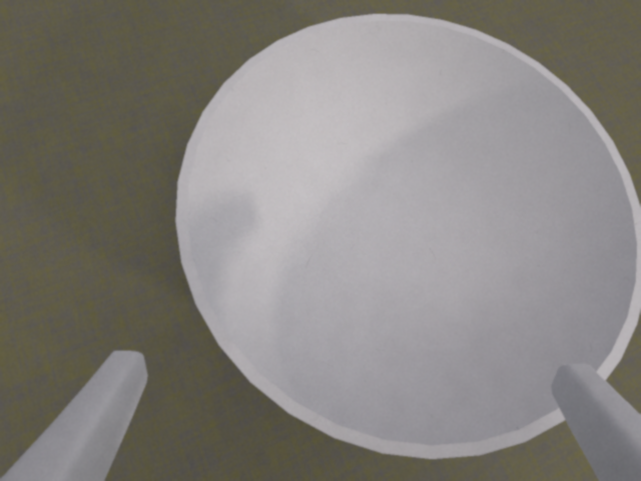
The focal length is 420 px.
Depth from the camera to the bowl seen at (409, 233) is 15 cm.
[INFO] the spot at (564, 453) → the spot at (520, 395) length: 4.8 cm
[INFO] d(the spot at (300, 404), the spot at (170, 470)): 6 cm
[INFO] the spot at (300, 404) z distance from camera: 9.2 cm
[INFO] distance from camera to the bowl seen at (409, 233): 15 cm
